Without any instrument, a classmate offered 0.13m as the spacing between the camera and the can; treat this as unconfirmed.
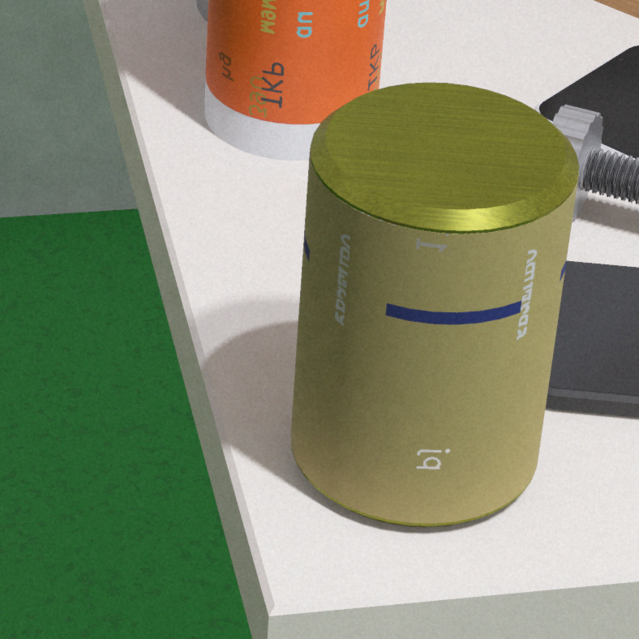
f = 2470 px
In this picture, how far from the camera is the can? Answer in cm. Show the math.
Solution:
Physical size ~ 7.3 cm
Edges: (300, 286), (557, 323)
Size in the image = sqrt((557 - 300)**2 + (323 - 286)**2) = 260 px
Depth = focal length * physical size / size in the image = 2470 * 7.3 / 260 = 69.3 cm
